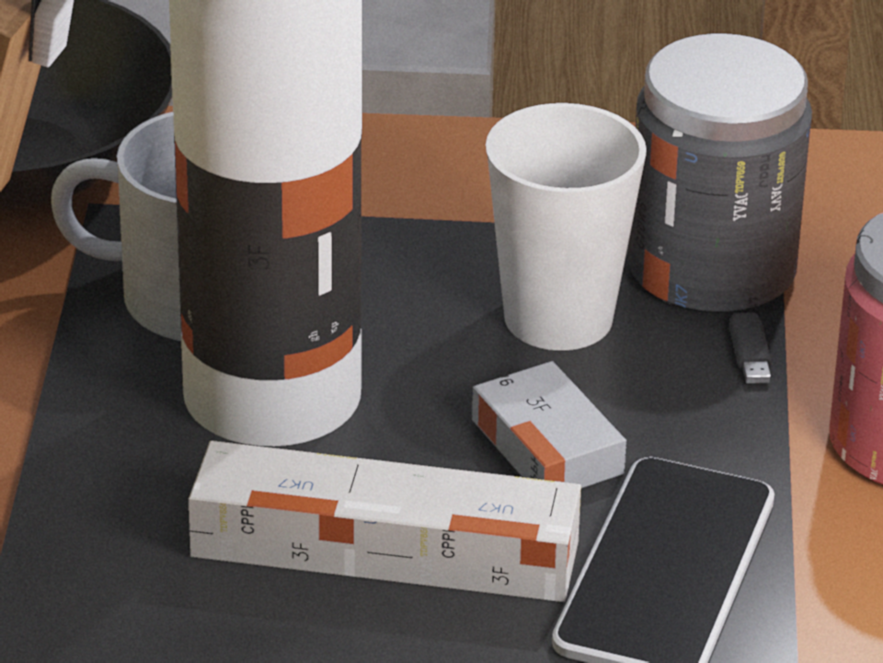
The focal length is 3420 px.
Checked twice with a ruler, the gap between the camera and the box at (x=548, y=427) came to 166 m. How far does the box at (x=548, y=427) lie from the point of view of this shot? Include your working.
166 m can't be right, so I'll go by the picture.
True size ~ 5.1 cm
Edges: (511, 464), (584, 396)
Apparent size = sqrt((584 - 511)**2 + (464 - 396)**2) = 100 px
Depth = focal length * true size / apparent size = 3420 * 5.1 / 100 = 174.4 cm
